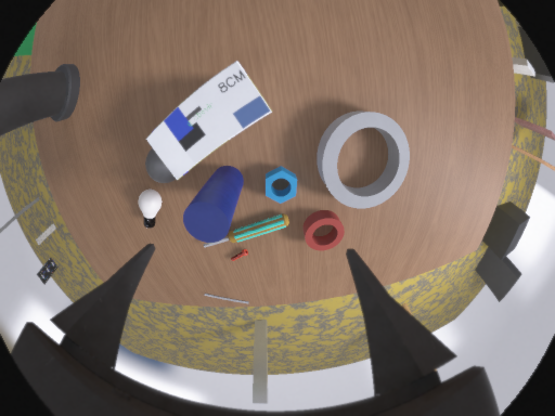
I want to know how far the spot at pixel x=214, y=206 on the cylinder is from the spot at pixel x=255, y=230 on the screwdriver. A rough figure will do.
Just about 0.1 meters.
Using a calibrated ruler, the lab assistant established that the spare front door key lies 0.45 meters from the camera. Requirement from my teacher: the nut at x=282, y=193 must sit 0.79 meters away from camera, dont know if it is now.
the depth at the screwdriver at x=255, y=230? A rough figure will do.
The camera is 0.22 meters from the screwdriver at x=255, y=230.
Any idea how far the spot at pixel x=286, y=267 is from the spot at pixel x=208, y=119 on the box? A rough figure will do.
roughly 0.23 meters
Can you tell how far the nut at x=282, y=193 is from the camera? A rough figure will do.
Close to 0.2 meters.
